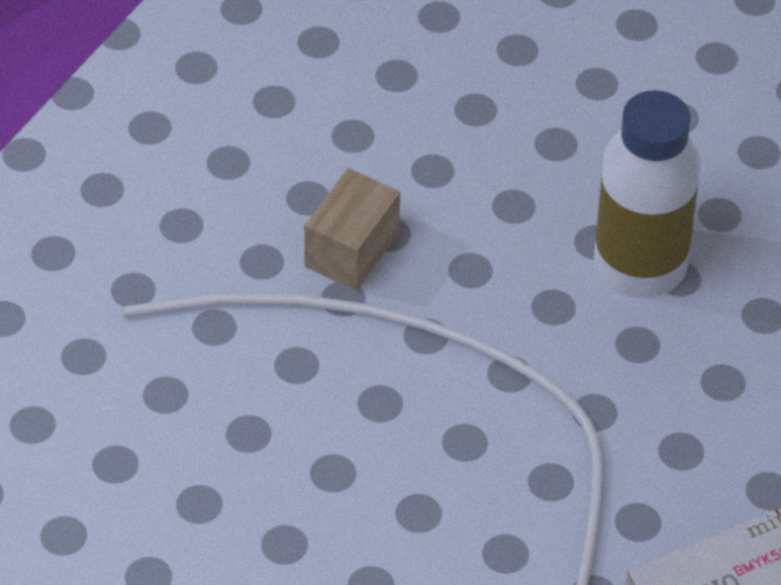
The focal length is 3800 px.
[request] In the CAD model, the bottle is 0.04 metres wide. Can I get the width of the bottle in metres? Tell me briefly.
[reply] 0.04 metres wide.
